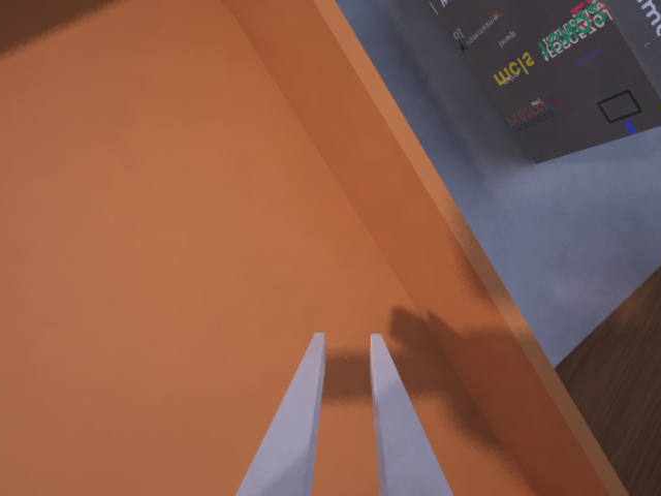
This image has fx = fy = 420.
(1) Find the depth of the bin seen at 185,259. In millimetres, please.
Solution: 157
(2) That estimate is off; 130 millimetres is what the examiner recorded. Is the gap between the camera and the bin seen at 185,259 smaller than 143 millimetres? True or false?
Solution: True.
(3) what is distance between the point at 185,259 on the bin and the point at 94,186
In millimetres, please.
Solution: 34
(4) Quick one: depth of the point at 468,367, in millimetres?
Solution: 134
